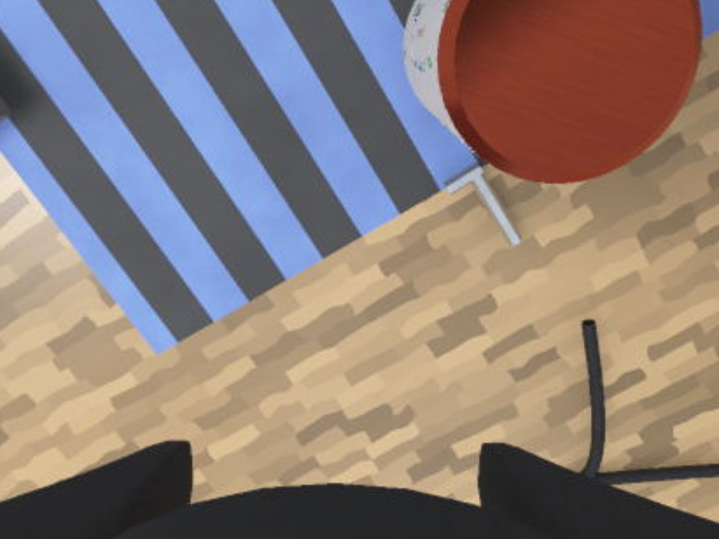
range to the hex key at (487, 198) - 30.4 centimeters.
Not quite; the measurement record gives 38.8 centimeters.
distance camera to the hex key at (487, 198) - 38.8 centimeters.
